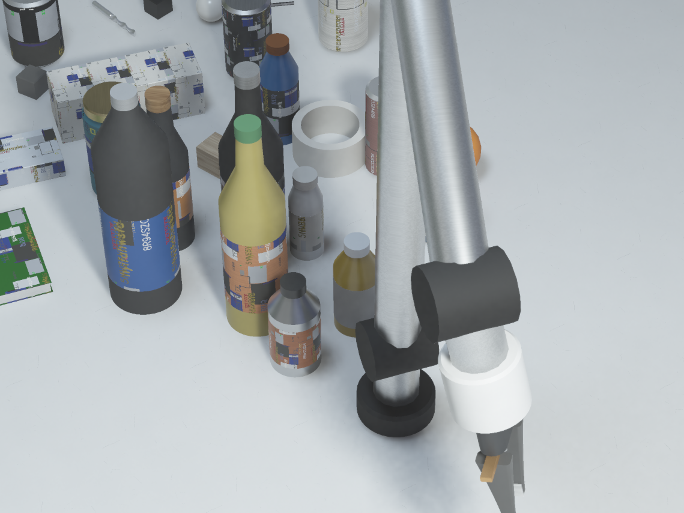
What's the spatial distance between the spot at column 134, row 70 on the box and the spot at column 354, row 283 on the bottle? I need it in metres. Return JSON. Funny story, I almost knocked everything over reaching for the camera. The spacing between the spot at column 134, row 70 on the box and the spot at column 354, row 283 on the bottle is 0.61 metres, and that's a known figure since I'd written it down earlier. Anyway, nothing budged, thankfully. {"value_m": 0.61}
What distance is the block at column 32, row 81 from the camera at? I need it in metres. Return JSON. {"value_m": 3.02}
